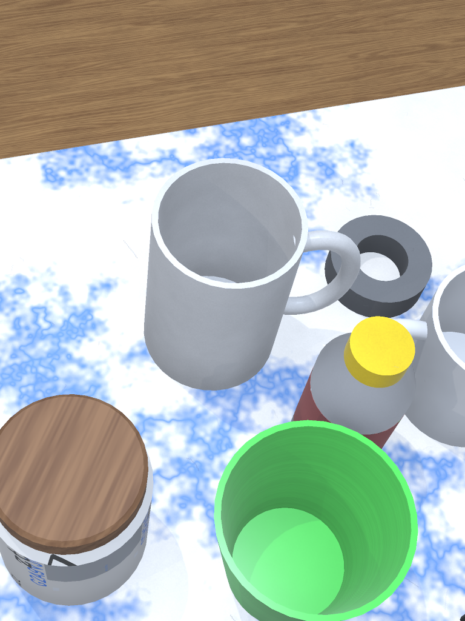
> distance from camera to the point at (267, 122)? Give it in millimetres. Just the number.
639
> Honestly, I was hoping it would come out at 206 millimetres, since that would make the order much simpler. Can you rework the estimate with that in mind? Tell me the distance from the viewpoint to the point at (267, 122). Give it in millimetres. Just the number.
639
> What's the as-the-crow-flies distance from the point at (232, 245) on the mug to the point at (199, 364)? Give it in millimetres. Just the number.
72
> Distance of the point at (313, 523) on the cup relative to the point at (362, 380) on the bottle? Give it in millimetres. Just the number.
103
